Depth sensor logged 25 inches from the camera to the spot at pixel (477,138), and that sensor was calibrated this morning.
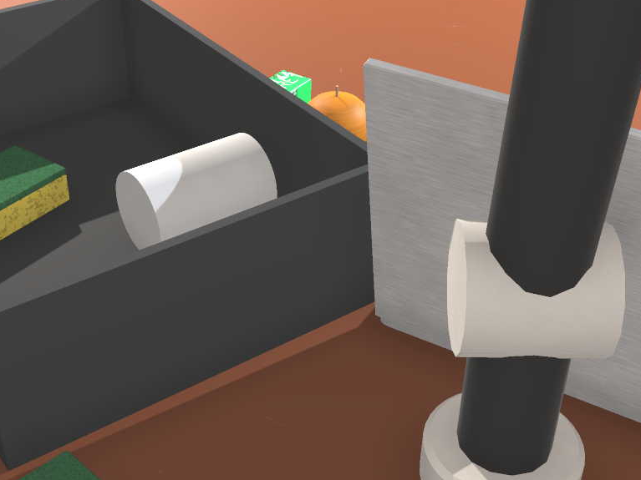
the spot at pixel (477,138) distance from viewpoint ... 25 inches.
